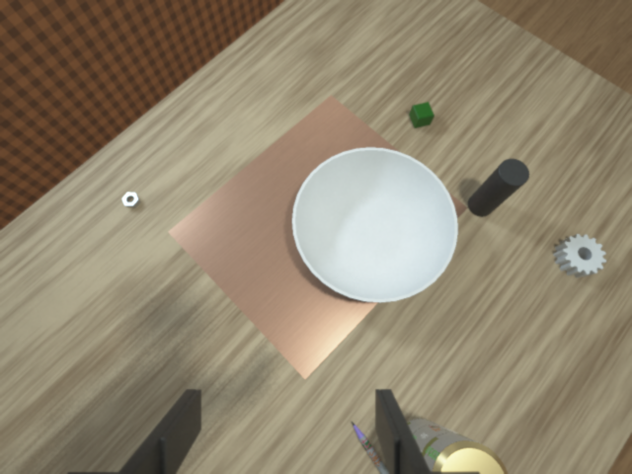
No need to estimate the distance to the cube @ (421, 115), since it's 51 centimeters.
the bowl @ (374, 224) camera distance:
48.1 centimeters
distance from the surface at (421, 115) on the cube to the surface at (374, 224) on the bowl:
16.1 centimeters
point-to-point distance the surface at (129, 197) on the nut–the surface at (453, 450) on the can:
44.5 centimeters
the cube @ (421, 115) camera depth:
51 centimeters
